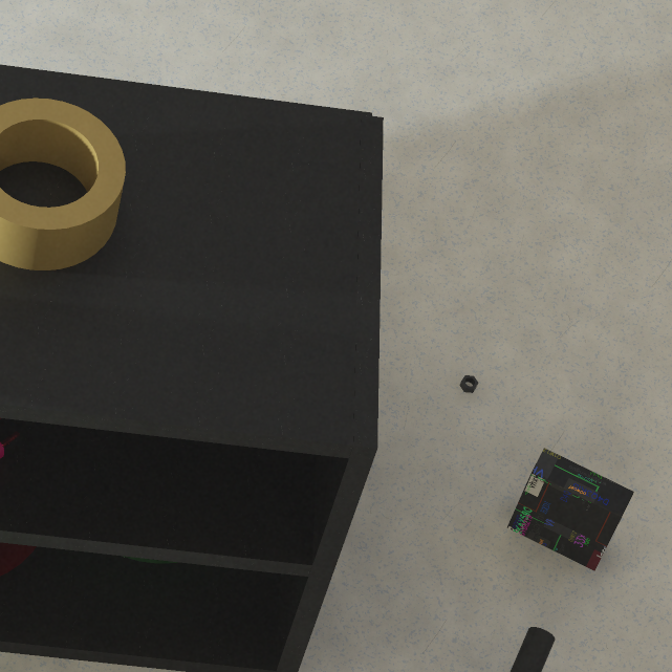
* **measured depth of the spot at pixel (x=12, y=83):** 2.1 metres
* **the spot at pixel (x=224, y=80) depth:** 2.6 metres
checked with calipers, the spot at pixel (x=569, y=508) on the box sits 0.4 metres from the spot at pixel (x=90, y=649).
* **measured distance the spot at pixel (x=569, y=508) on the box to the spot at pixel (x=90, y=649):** 0.4 metres
